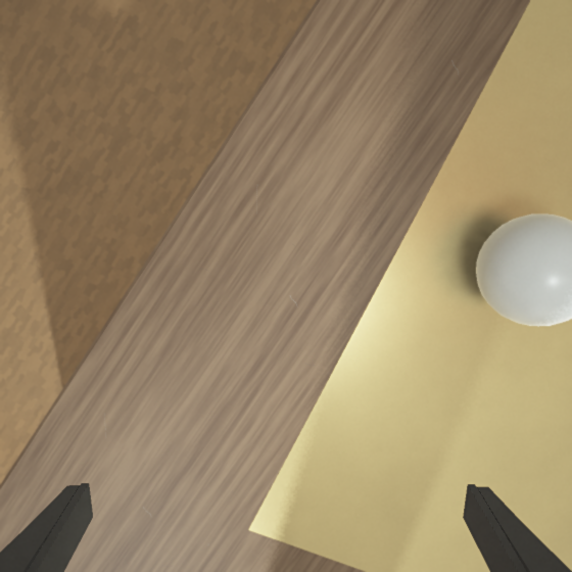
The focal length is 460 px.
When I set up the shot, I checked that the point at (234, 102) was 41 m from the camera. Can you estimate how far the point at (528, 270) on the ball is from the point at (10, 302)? 44 in
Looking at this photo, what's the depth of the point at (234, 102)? It looks closer to 40.8 in, so I'd double-check that 41 m.
